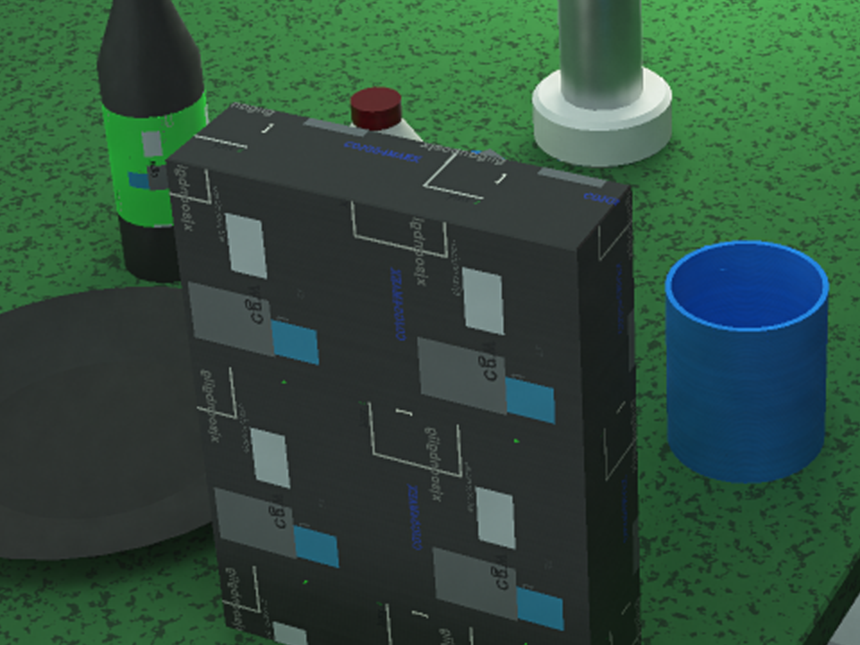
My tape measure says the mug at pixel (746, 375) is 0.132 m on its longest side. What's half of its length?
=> 0.066 m
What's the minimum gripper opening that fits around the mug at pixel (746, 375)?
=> Roughly 0.084 m
